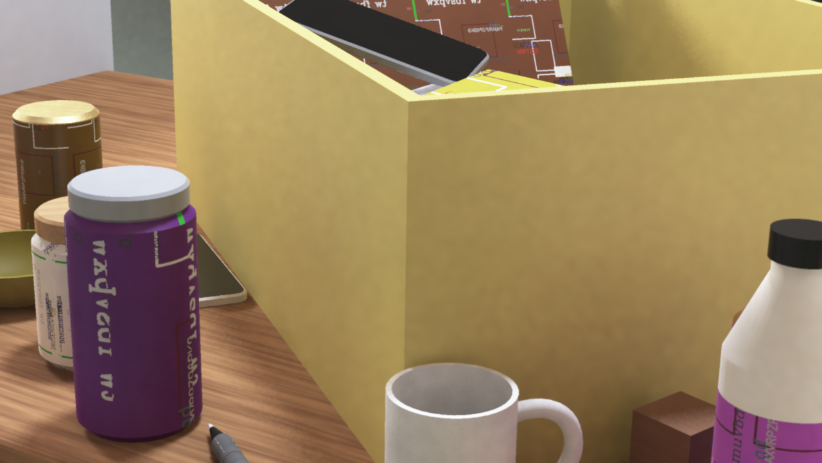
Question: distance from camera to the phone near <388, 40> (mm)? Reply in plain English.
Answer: The distance from the camera to the phone near <388, 40> is 1058 mm.

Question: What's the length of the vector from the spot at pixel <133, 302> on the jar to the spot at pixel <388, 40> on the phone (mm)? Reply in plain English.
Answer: Going straight from the spot at pixel <133, 302> on the jar to the spot at pixel <388, 40> on the phone covers 356 mm.

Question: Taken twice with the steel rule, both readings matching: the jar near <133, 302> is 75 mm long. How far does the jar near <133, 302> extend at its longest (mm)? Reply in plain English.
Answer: The span of the jar near <133, 302> along its longest direction is 75 mm.

